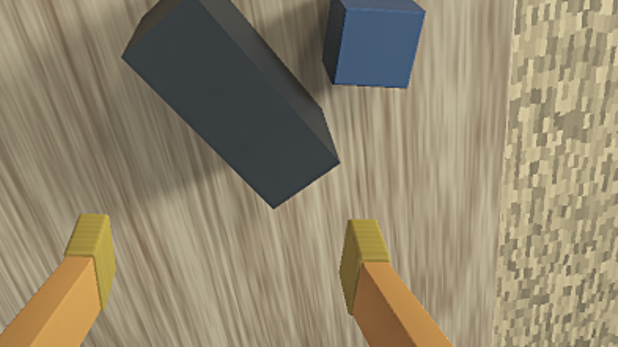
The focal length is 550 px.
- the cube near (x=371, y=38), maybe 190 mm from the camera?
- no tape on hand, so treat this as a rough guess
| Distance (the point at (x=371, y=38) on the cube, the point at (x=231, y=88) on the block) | 72 mm |
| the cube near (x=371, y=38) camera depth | 265 mm |
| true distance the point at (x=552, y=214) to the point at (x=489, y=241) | 1059 mm |
